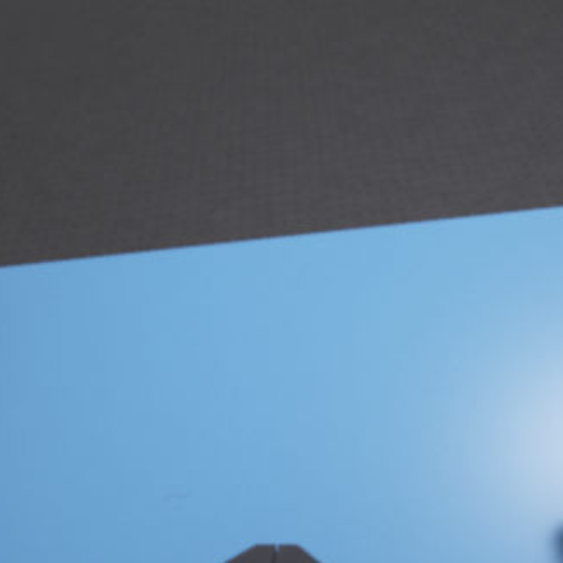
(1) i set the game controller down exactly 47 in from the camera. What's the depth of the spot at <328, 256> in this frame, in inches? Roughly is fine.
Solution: That's 13 in.
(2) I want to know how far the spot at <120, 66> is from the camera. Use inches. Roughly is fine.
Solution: Its depth is about 85 in.
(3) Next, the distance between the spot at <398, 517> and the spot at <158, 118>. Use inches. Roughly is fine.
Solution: Around 73 in.
